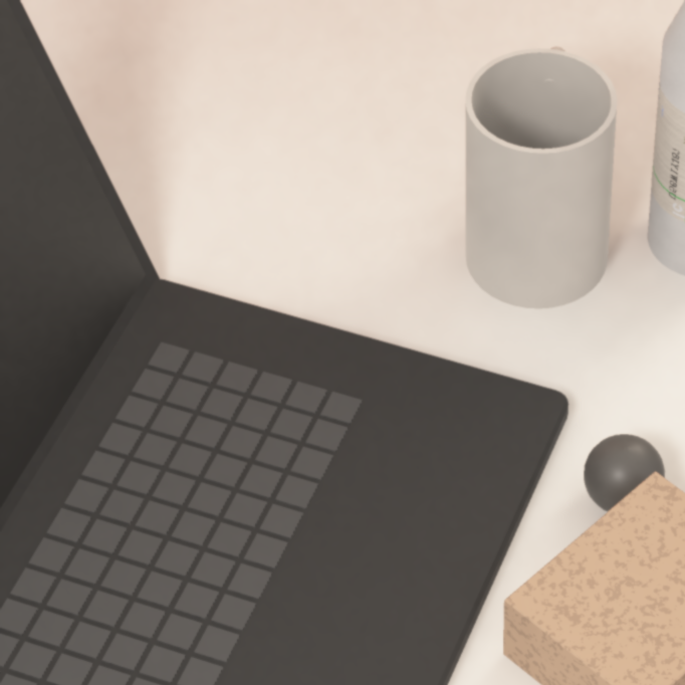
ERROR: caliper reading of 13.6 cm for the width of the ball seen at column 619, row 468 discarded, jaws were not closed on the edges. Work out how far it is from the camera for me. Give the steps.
Real size ≈ 3.8 cm
Edge pixels: (585, 487), (653, 446)
Size in the image = √((653 - 585)² + (487 - 446)²) = 79 px
Focal length ≈ 2510 px
Depth = focal length × real size / size in the image = 2510 × 3.8 / 79 = 120.7 cm
